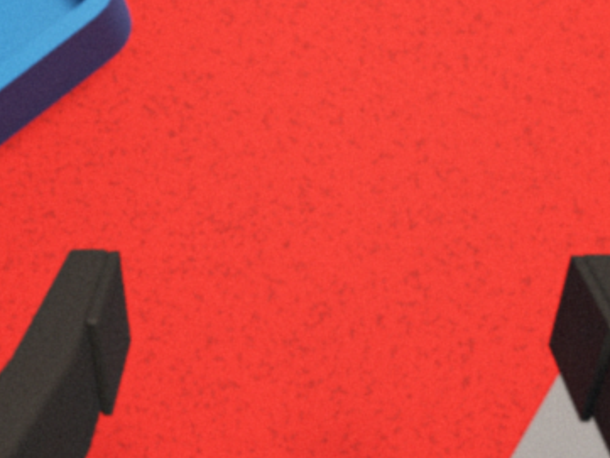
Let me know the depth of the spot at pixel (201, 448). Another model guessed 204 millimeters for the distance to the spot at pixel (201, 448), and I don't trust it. 282 millimeters
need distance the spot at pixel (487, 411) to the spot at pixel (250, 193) 123 millimeters
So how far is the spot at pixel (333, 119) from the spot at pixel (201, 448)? 137 millimeters
